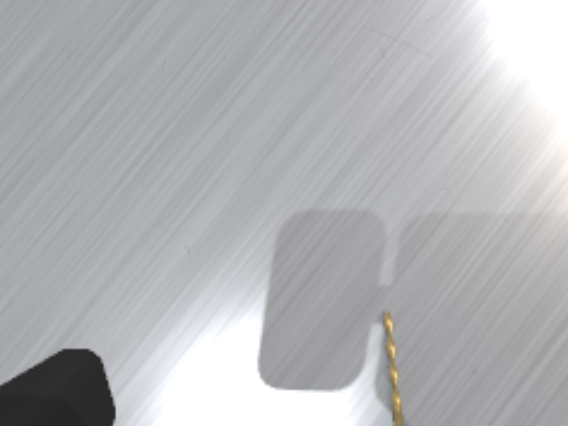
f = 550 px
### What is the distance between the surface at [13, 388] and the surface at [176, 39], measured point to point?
My estimate is 142 millimetres.

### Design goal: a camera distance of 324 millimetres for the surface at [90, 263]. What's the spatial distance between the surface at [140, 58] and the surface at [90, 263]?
Around 73 millimetres.

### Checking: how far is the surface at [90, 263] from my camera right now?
Roughly 198 millimetres.

